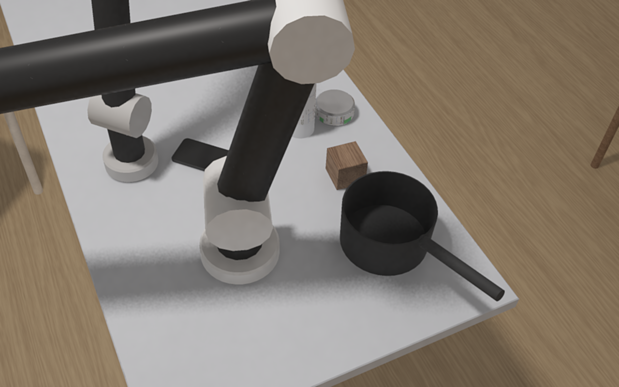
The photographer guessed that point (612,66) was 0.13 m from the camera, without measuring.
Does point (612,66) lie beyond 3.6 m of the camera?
no

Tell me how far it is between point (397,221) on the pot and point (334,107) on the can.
Around 0.3 m, point to point.

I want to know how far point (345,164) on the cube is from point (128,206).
Close to 0.42 m.

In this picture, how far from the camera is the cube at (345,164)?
It's about 1.38 m away.

